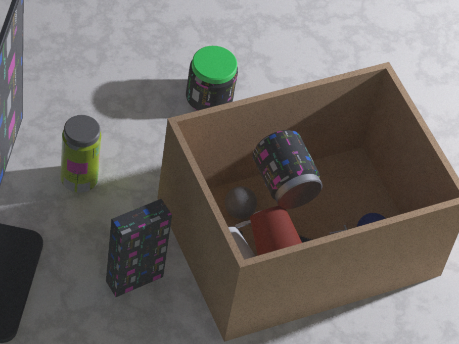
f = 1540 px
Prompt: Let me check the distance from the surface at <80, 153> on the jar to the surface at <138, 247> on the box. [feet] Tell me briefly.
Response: Roughly 0.7 ft.

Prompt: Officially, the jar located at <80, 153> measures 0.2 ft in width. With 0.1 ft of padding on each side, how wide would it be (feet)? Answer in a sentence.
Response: That would be 0.4 ft.

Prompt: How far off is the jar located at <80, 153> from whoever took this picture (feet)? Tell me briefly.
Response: 8.1 ft.

